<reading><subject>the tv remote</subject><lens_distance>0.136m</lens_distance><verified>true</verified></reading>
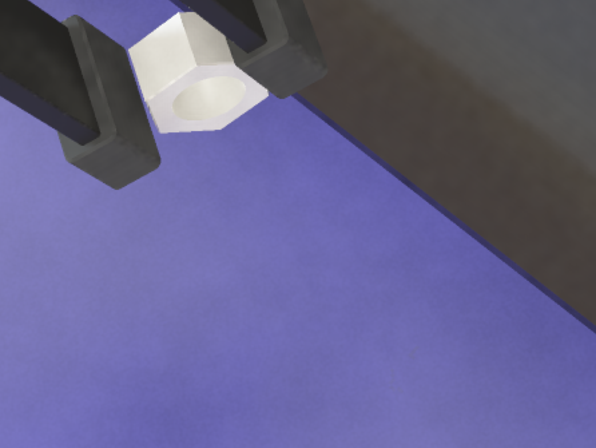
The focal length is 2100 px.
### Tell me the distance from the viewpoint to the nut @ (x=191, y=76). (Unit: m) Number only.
0.331

